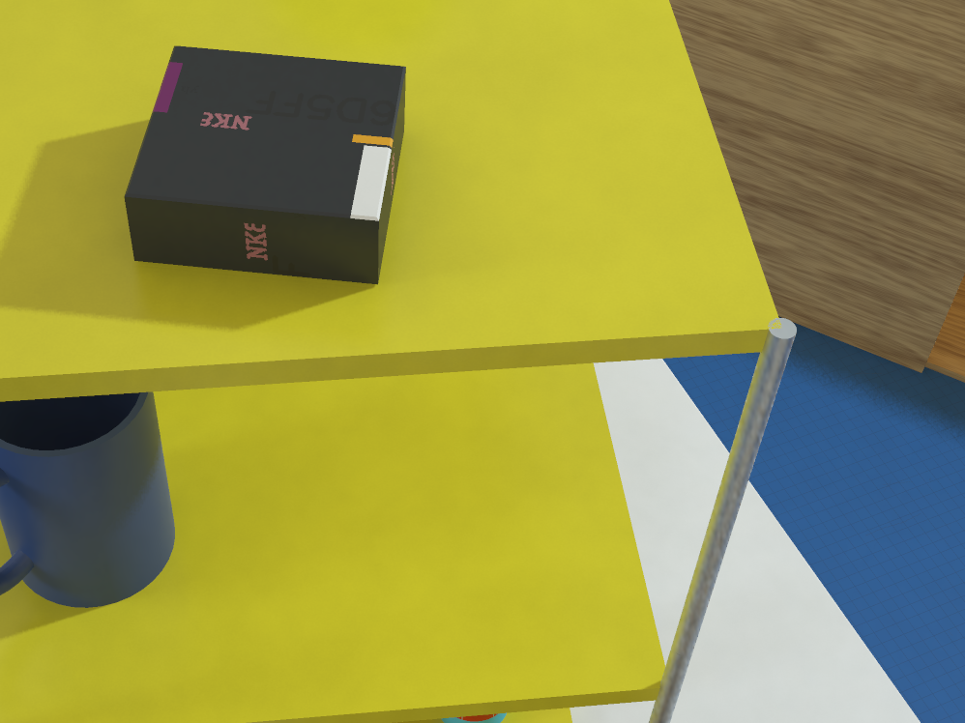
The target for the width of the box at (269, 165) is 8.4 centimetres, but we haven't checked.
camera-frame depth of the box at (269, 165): 47.7 centimetres
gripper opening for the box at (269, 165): 8 centimetres
